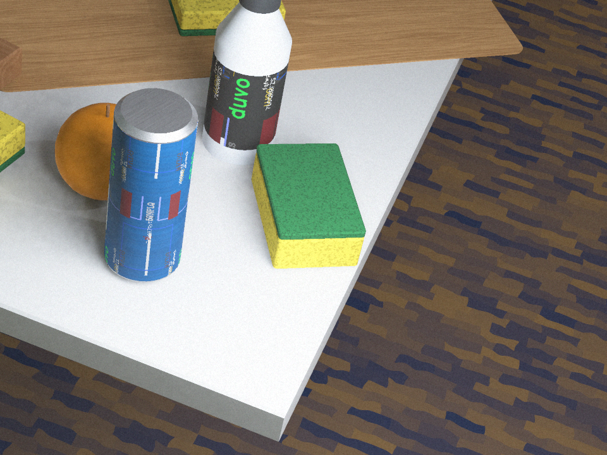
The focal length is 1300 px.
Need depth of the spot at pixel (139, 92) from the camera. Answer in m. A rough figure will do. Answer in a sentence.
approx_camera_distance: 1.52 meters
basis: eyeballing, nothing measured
The distance from the camera to the spot at pixel (139, 92) is 0.83 meters.

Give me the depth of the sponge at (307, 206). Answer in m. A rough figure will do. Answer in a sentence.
The z-distance from the camera to the sponge at (307, 206) is 0.92 meters.

